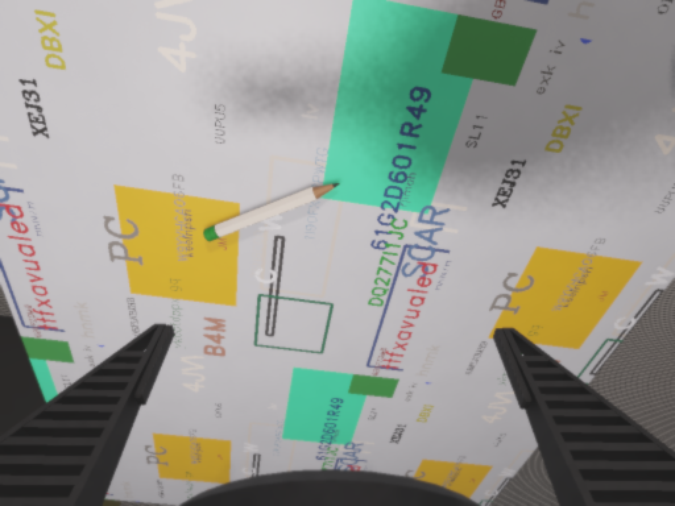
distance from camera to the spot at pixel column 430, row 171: 0.28 m
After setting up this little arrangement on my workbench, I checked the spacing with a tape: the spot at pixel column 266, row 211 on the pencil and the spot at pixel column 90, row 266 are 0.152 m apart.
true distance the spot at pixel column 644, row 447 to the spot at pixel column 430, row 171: 0.204 m
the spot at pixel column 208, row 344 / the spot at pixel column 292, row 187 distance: 0.175 m
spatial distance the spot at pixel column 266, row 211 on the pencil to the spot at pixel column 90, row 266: 0.152 m
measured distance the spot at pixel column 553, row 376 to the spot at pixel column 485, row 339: 0.261 m
